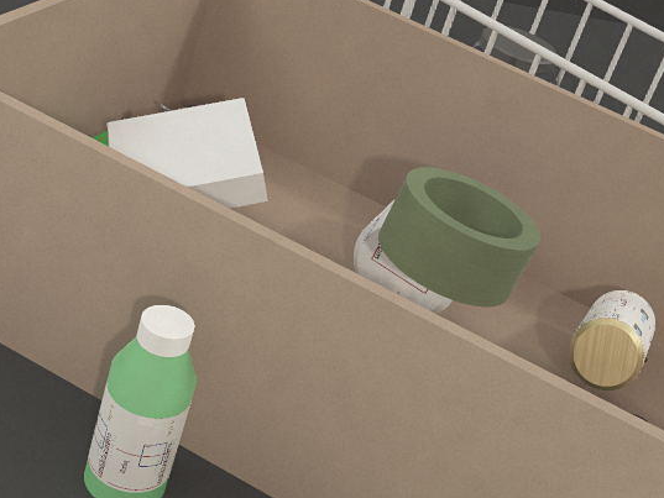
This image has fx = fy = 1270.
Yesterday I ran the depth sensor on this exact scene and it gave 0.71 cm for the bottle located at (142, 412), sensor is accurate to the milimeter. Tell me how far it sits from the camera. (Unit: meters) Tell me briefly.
Roughly 0.71 metres. The 0.71 cm figure must have the wrong number or unit.

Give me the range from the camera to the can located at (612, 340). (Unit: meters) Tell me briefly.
Approximately 0.9 metres.

